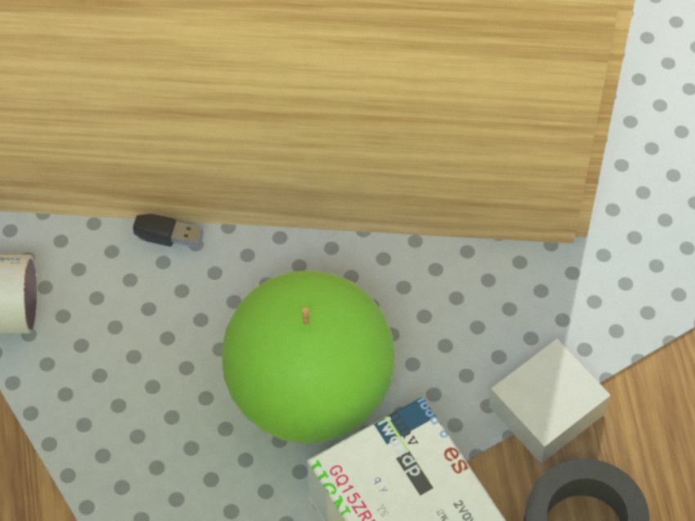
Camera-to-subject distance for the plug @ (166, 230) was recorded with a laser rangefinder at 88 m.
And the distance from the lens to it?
Roughly 87.7 cm. The 88 m figure must have the wrong number or unit.
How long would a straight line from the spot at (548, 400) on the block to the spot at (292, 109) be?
15.8 cm
